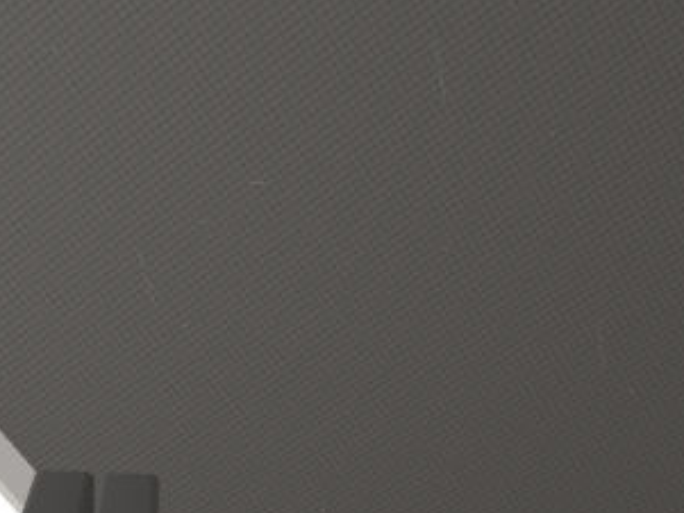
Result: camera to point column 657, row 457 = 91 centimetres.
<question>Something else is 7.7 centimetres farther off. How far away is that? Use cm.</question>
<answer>It works out to 98.7 centimetres.</answer>
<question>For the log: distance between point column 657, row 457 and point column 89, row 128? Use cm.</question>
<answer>Straight line: 68.5 centimetres.</answer>
